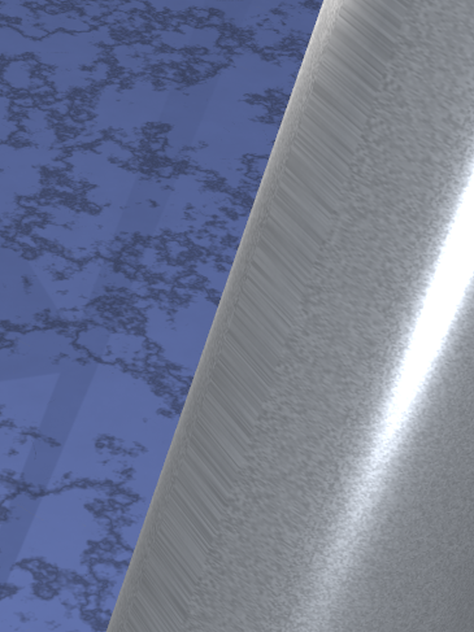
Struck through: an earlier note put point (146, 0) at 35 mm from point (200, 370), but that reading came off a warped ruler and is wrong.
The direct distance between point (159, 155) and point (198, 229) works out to 188 mm.
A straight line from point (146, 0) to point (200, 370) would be 2758 mm long.
